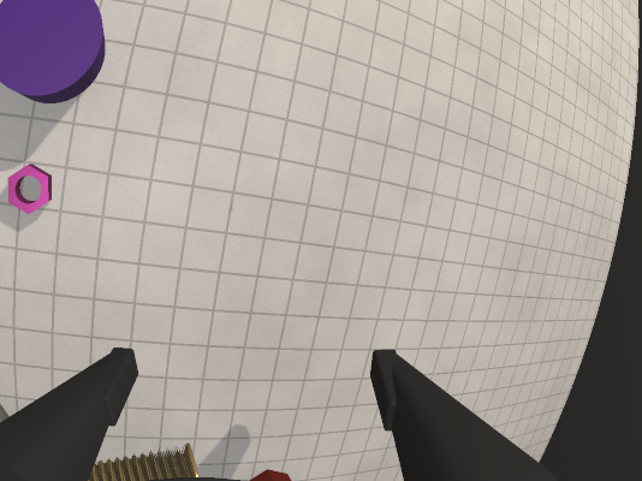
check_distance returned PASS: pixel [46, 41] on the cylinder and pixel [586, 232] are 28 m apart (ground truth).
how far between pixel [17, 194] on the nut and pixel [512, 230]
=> It's about 21 centimeters.
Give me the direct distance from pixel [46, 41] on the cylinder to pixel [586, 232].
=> About 28.2 centimeters, going by the photo. Is 28 m a typo?
